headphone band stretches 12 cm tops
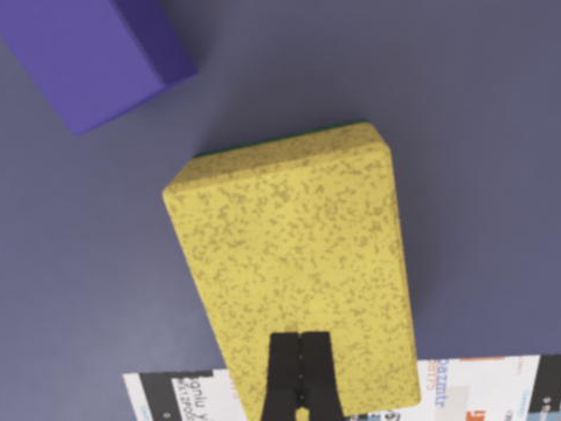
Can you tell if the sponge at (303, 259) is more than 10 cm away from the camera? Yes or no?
Yes.
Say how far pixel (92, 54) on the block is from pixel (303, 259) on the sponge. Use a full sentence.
As the crow flies, pixel (92, 54) on the block to pixel (303, 259) on the sponge is 8 cm.
